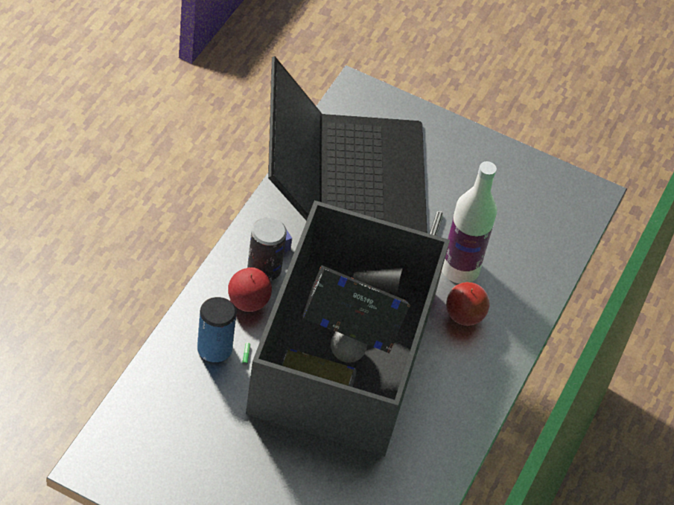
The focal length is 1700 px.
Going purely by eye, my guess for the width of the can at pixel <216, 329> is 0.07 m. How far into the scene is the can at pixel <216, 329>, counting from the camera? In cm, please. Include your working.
True size ≈ 6.4 cm
Edges: (198, 327), (234, 331)
Size in pixels = √((234 − 198)² + (331 − 327)²) = 36 px
Depth = focal length × true size / size in pixels = 1700 × 6.4 / 36 = 302.2 cm
